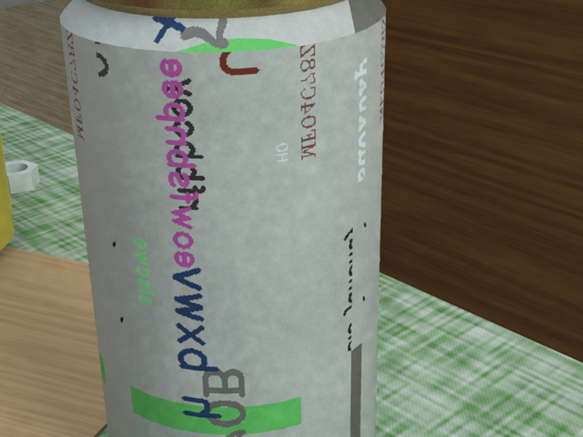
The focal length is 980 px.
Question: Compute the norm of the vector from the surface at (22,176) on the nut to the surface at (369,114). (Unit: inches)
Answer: 9.8

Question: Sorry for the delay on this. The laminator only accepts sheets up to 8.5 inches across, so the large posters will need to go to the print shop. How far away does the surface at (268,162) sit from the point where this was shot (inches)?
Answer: 7.4

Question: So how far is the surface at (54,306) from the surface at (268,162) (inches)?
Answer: 6.4

